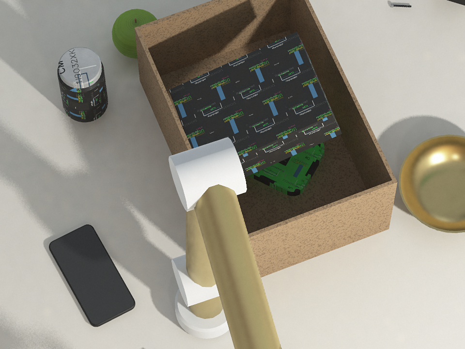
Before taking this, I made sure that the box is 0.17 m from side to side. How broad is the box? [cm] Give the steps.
Actual span = 17.0 cm (from the question)
No estimate is needed, so the answer is 17.0 cm.
